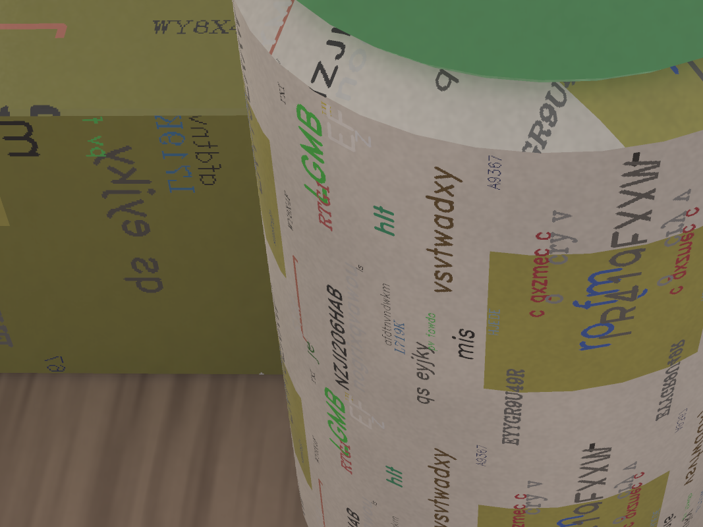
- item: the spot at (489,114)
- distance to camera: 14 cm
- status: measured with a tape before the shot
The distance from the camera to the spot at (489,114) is 14 cm.
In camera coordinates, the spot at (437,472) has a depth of 19 cm.
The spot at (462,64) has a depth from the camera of 14 cm.
